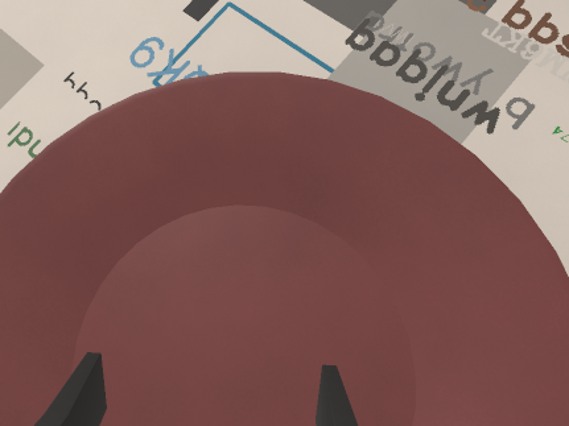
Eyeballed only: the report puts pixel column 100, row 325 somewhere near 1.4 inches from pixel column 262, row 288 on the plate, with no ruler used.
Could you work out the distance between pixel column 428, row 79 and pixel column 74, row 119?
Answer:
about 5.8 inches
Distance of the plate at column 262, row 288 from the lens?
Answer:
about 6.2 inches
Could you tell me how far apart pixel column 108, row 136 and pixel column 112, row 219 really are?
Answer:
about 1.2 inches
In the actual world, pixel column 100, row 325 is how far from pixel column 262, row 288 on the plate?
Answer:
about 2.4 inches
